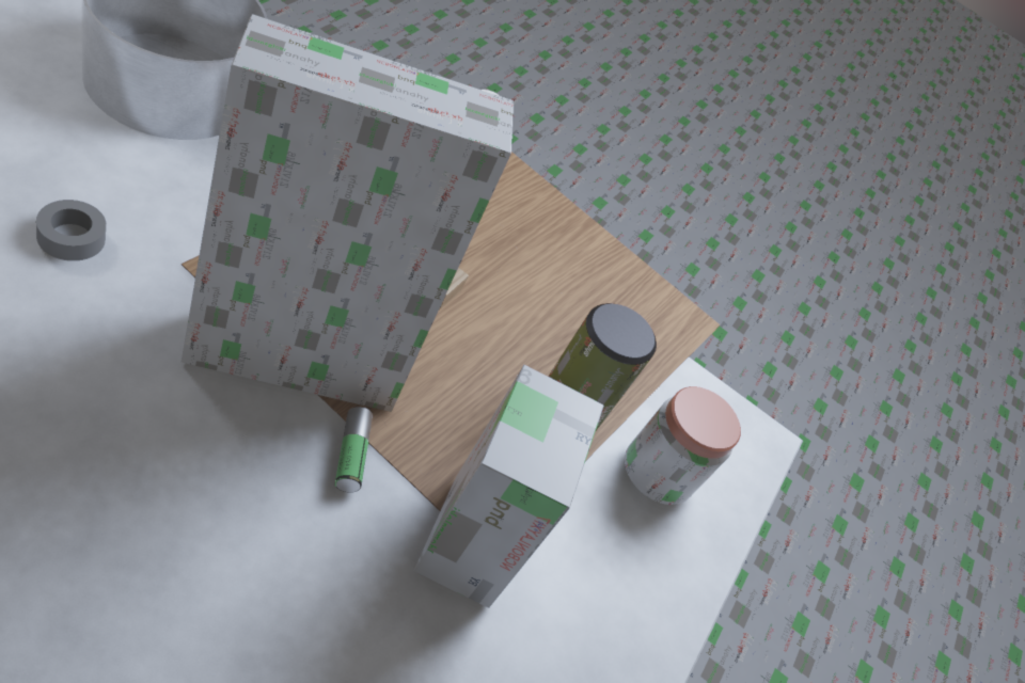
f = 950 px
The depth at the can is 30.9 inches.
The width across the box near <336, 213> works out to 7 inches.
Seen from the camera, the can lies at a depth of 30.9 inches.
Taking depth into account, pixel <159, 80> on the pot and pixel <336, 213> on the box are 13.5 inches apart.
